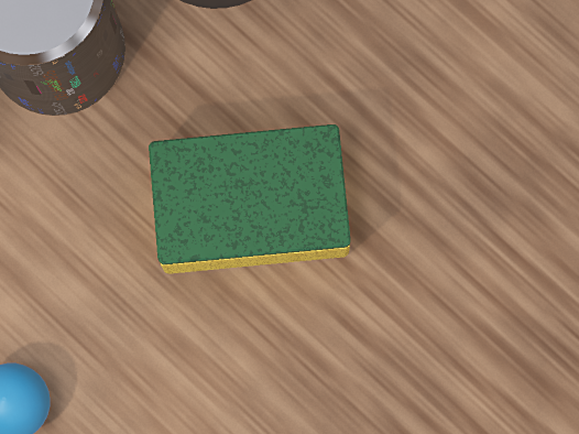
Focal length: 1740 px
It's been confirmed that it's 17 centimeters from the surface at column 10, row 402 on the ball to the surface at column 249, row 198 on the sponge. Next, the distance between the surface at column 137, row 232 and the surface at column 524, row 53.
25 centimeters.

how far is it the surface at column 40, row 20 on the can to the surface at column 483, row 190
28 centimeters.

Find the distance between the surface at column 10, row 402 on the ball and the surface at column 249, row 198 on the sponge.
17 centimeters.

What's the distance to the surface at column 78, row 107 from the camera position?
100 centimeters.

